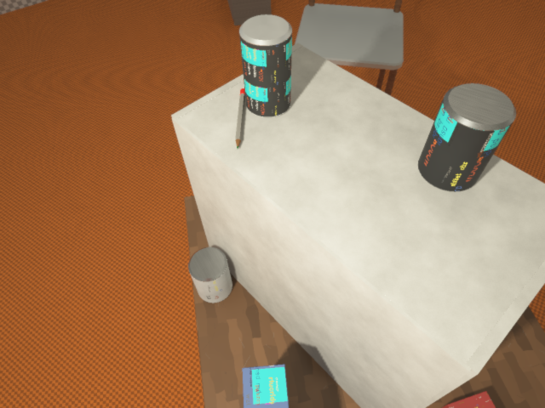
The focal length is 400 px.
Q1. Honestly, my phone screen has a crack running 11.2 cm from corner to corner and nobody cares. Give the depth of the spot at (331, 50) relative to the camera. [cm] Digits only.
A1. 163.1

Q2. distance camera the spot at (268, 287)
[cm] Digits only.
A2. 71.6

